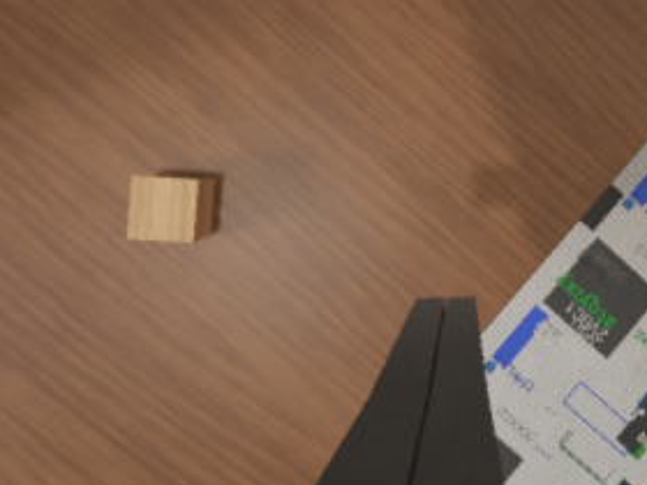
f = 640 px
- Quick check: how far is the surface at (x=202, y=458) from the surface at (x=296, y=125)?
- 22 cm.
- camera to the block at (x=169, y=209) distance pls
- 40.5 cm.
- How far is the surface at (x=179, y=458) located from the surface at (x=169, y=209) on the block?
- 16.3 cm.
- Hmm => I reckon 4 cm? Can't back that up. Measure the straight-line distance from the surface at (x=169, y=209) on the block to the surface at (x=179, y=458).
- 16.3 cm.
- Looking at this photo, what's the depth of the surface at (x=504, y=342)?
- 106.2 cm.
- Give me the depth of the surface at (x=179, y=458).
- 45.8 cm.
